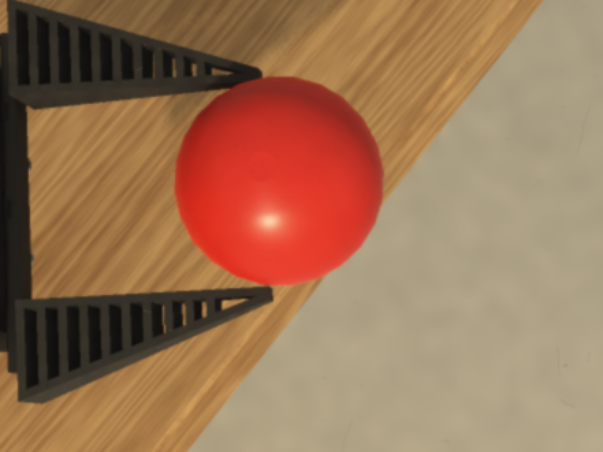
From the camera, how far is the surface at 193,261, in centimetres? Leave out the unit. 77
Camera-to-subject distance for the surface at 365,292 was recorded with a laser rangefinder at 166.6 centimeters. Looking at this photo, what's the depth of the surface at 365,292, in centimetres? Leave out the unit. 166.6
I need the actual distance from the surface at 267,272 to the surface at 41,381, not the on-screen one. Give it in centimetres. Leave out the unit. 9
